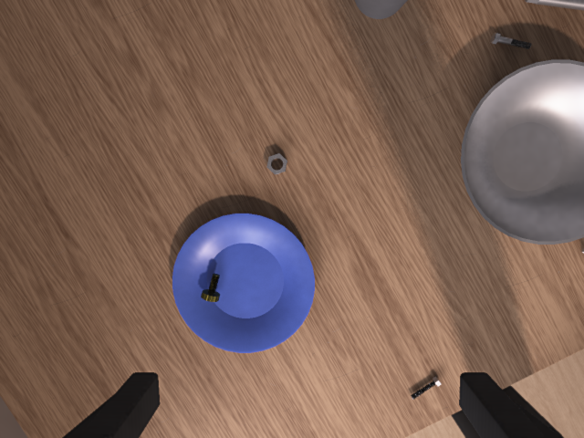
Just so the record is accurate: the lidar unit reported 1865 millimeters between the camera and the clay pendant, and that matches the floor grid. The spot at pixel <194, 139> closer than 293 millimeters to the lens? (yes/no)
No

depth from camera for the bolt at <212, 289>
It's 389 millimeters away.

